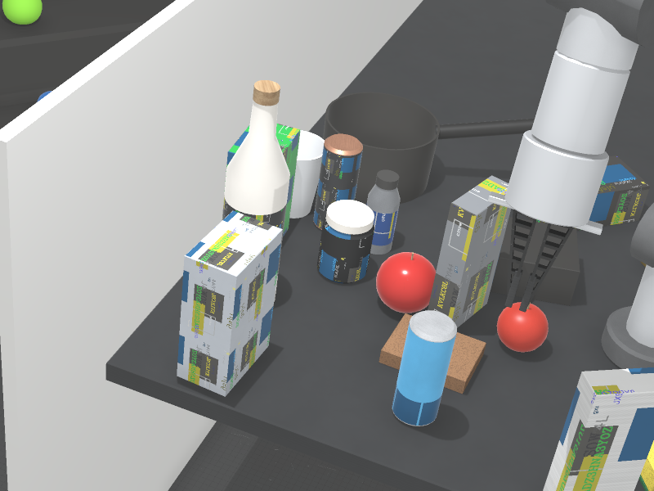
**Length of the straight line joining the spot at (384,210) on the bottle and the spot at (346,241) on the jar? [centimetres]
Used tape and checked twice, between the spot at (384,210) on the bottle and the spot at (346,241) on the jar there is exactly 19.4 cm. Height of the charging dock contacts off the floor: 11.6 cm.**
19.4 cm.

